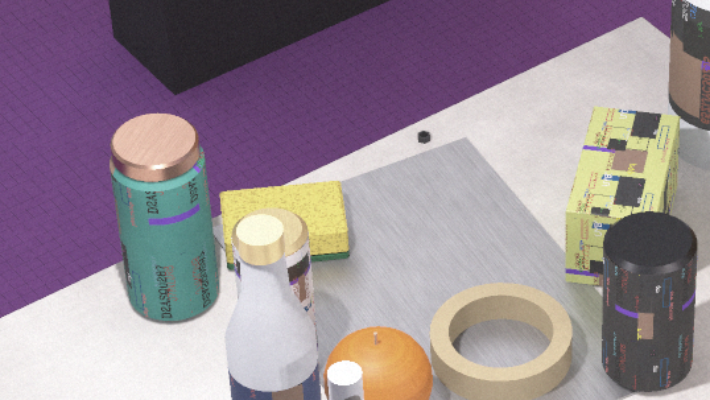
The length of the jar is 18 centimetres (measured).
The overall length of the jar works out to 18 centimetres.
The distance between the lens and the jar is 223 centimetres.
